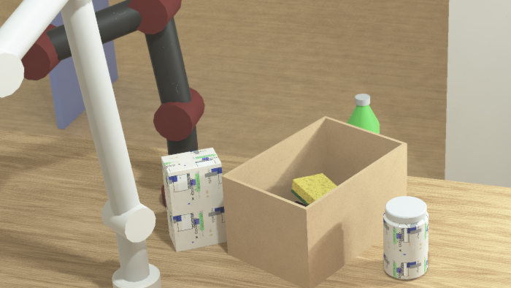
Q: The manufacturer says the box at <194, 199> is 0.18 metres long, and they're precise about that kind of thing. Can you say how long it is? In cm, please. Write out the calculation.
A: Actual span ≈ 18.0 cm (from the question)
There's nothing to calculate: the length is 18.0 cm.
